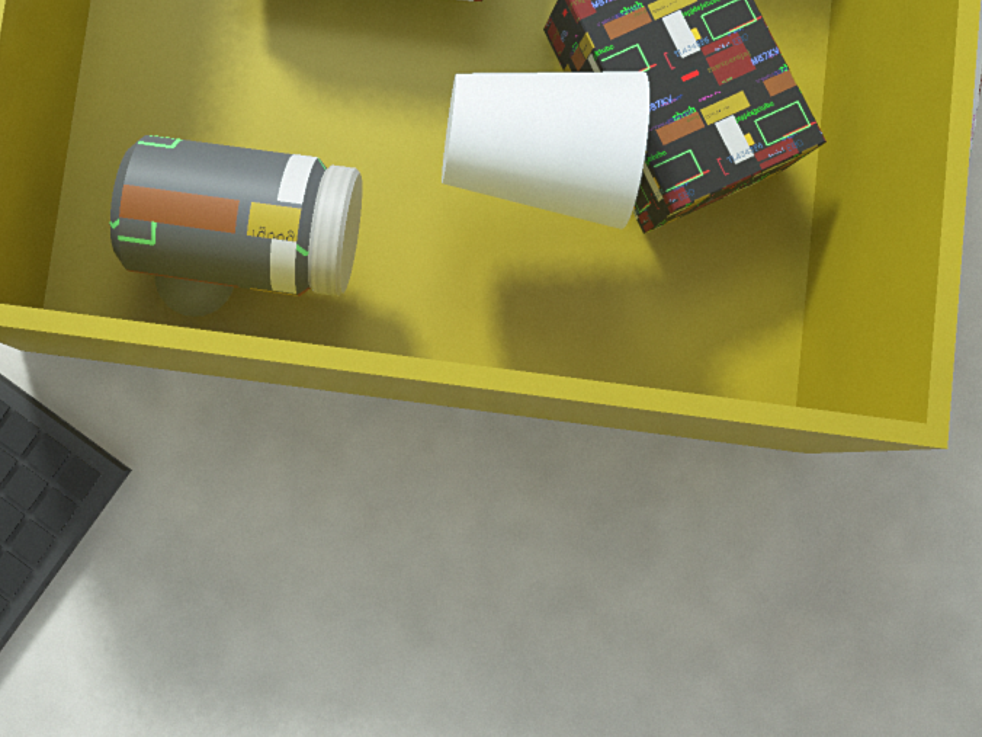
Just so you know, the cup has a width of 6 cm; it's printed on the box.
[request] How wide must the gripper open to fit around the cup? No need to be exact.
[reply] The stated value is 6 cm.
